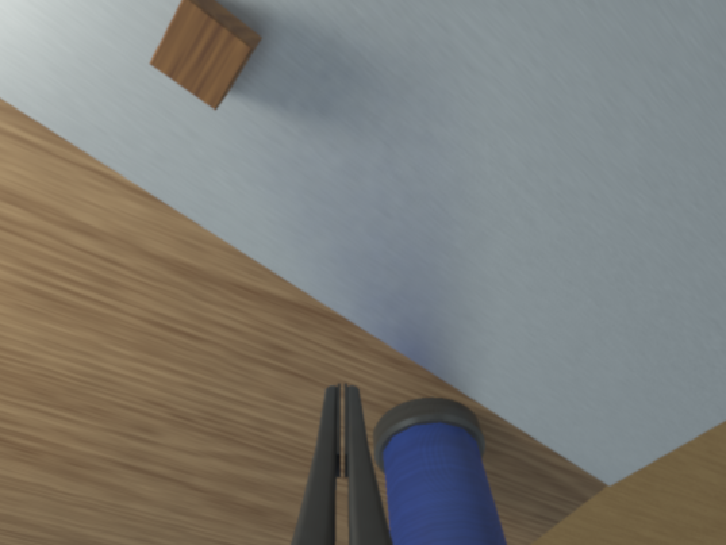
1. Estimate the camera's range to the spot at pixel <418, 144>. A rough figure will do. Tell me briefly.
Roughly 29 centimetres.
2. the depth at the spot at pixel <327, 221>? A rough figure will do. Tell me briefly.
31 centimetres from the camera.
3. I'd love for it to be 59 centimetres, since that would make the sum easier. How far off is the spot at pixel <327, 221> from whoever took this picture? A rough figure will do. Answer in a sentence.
The depth is 31 centimetres.
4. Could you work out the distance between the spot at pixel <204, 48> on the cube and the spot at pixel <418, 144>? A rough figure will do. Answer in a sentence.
I'd say 12 centimetres.
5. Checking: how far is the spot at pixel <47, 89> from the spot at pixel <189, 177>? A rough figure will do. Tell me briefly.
About 8 centimetres, straight-line.
